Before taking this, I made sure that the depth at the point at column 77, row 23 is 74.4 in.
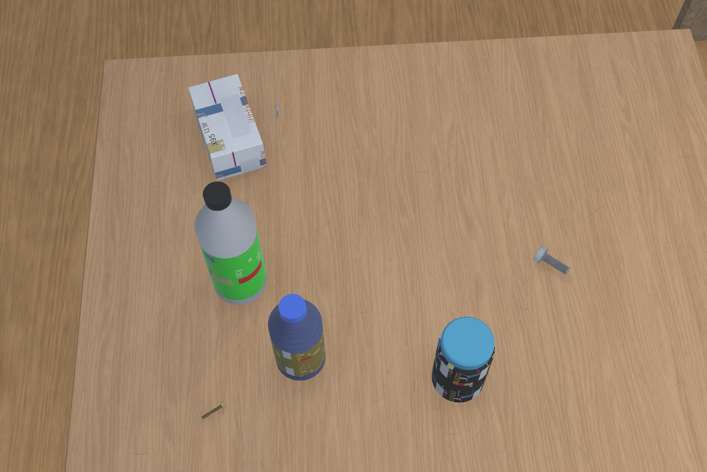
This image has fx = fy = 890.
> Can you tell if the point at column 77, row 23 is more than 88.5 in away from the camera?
no
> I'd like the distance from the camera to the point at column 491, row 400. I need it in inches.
31.5 in
